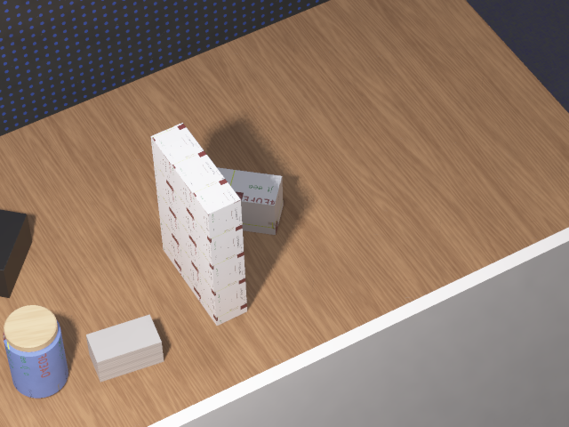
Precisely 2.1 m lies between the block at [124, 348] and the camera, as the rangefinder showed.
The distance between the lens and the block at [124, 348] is 2.1 m.
